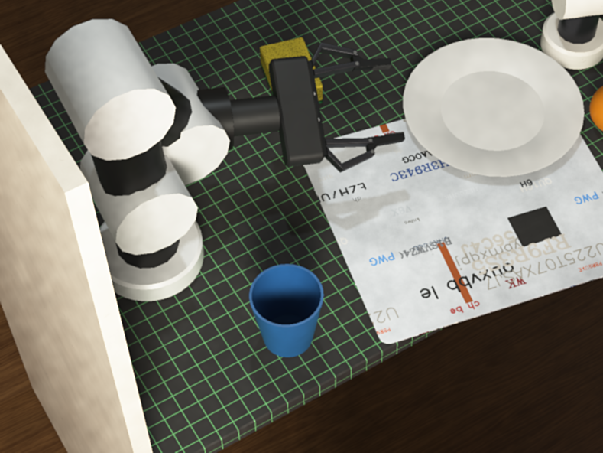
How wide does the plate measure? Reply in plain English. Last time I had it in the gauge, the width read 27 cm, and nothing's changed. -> The plate measures 27 cm across.
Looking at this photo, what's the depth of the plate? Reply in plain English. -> The depth of the plate is 199 cm.
